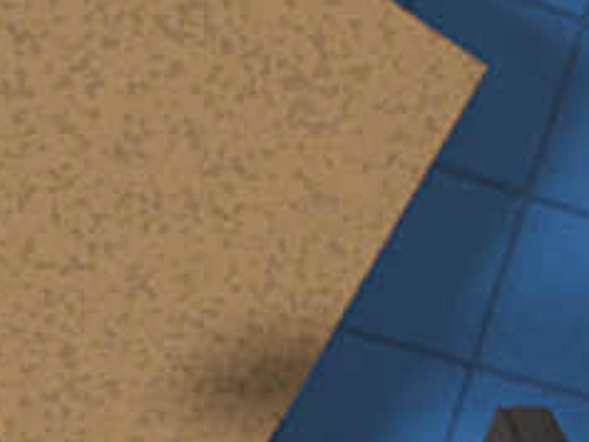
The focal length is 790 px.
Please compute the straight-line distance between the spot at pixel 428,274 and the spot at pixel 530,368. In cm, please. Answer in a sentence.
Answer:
The direct distance between the spot at pixel 428,274 and the spot at pixel 530,368 works out to 3.1 centimeters.
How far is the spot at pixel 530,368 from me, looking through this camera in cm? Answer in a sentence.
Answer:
Relative to the camera, the spot at pixel 530,368 sits at a depth of 17.4 centimeters.
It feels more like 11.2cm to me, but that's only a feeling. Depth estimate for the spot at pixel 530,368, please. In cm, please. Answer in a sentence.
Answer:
The camera sees the spot at pixel 530,368 at a depth of 17.4 centimeters.
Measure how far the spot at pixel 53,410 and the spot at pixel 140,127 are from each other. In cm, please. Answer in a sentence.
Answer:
As the crow flies, the spot at pixel 53,410 to the spot at pixel 140,127 is 4.7 centimeters.
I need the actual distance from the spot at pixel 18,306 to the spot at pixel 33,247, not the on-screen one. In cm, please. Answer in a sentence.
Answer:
The direct distance between the spot at pixel 18,306 and the spot at pixel 33,247 works out to 1 centimeter.
